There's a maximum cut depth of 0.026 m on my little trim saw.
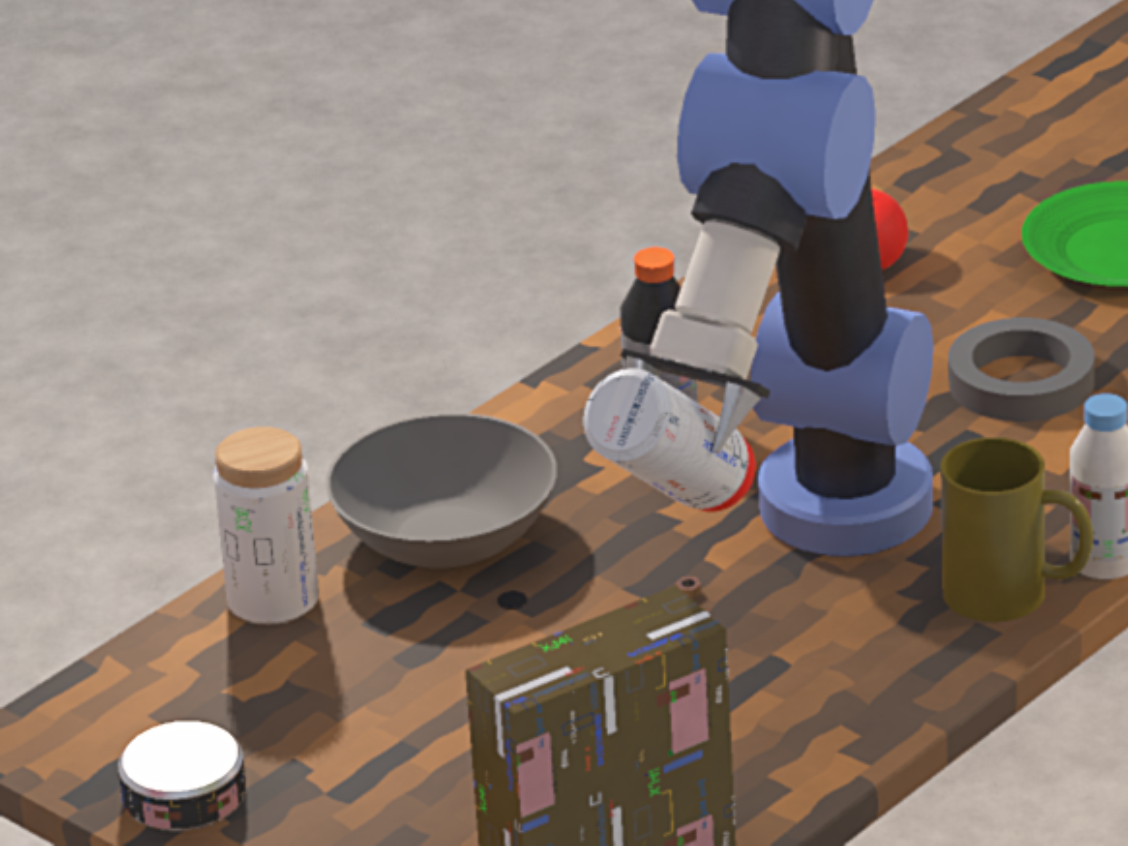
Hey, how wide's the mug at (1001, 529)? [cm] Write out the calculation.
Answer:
Depth ≈ 360.6 cm
Edges: (943, 530), (1092, 527)
Apparent size = √((1092 − 943)² + (530 − 527)²) = 149 px
Focal length ≈ 5070 px
Actual size = depth × apparent size ÷ focal length = 360.6 × 149 ÷ 5070 = 10.6 cm
